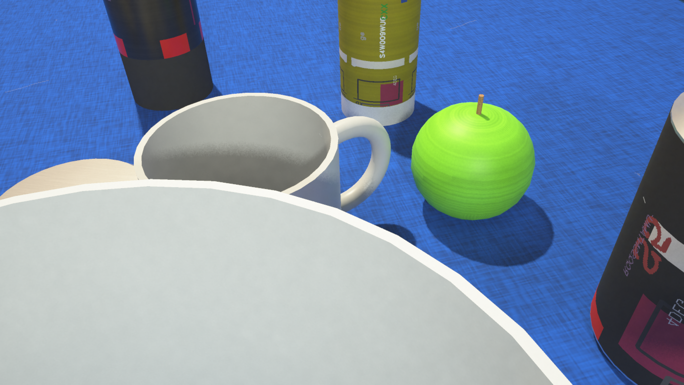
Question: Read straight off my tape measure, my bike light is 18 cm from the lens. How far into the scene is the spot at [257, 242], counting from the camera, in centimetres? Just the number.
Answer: 15

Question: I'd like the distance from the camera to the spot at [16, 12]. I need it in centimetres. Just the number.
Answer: 55.6

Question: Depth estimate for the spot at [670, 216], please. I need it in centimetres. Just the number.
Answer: 17.7

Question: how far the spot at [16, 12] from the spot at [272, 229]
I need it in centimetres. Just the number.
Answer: 55.3

